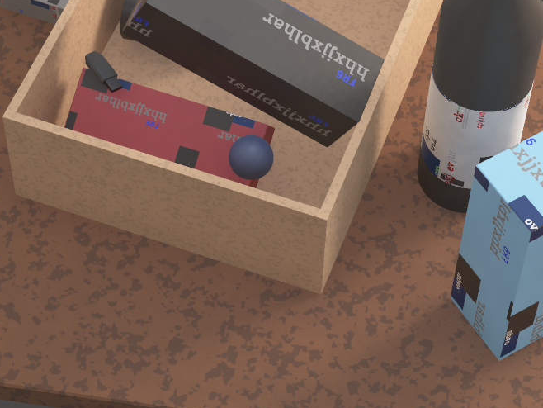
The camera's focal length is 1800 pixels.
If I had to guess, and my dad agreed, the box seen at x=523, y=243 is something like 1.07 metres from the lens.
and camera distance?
1.43 metres.
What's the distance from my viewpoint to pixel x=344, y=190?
1.56 metres.
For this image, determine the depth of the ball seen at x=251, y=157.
1.58 metres.
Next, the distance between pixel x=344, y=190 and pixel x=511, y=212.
0.18 metres.
